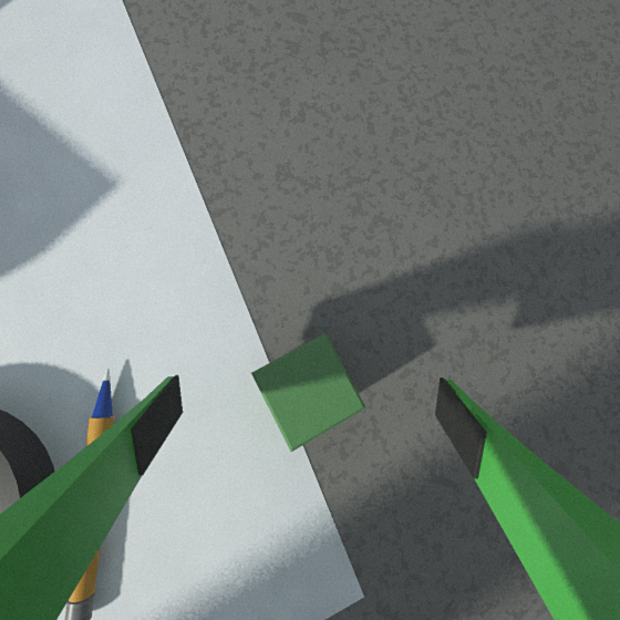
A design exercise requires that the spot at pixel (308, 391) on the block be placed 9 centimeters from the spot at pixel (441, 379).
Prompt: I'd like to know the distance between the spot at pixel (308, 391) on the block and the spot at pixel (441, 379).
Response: 5.5 centimeters

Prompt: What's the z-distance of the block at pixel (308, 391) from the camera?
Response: 14.6 centimeters

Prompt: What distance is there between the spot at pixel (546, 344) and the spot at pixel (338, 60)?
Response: 22.7 centimeters

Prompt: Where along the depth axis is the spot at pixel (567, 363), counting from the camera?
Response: 20.2 centimeters

